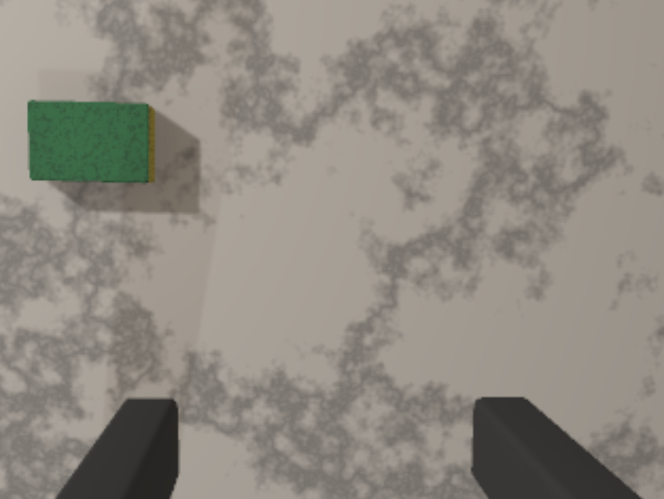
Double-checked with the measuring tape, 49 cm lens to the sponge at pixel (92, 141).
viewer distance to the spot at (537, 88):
56.2 cm
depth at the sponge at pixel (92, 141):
49 cm
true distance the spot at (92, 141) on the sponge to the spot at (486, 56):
35.1 cm
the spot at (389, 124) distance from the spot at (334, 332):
19.6 cm
